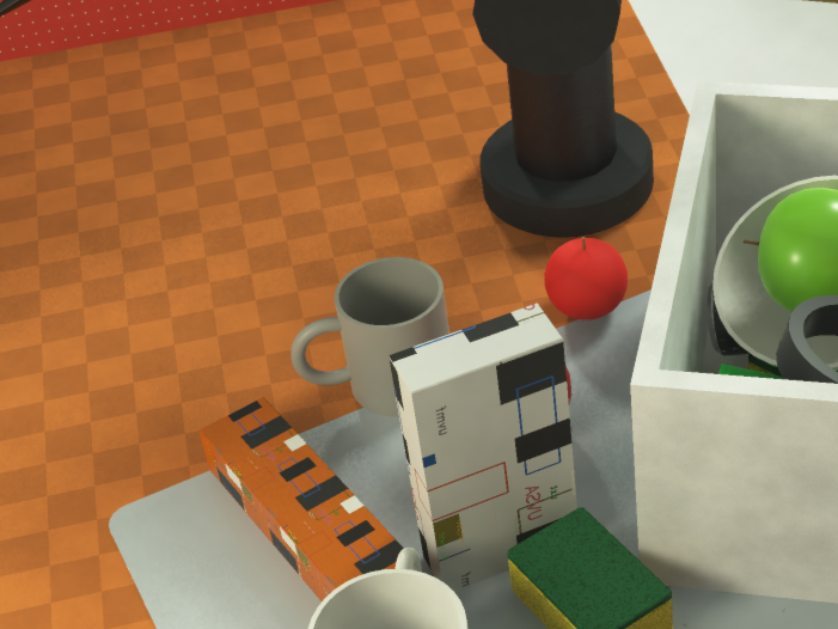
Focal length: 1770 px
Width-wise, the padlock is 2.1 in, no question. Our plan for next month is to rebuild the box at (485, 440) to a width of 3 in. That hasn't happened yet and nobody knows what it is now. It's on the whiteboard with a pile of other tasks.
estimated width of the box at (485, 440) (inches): 3.9
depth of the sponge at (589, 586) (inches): 41.2
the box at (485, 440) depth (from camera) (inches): 40.5
